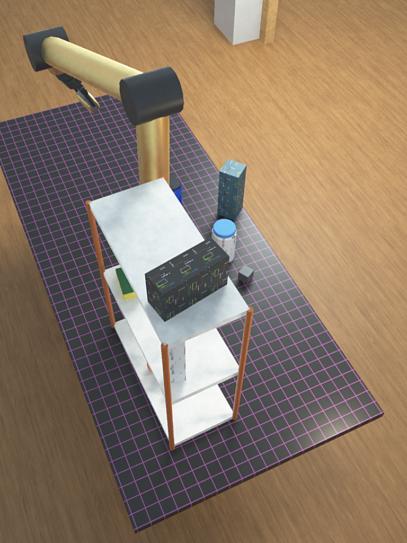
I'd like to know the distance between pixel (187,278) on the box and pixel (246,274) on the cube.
Roughly 31.3 inches.
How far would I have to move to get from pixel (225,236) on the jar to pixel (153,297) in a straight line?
Around 29.1 inches.
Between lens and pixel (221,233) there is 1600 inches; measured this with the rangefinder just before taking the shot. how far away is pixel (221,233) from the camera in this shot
Roughly 73.5 inches. The 1600 inches figure must have the wrong number or unit.
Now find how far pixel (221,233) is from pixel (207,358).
About 21.5 inches, straight-line.
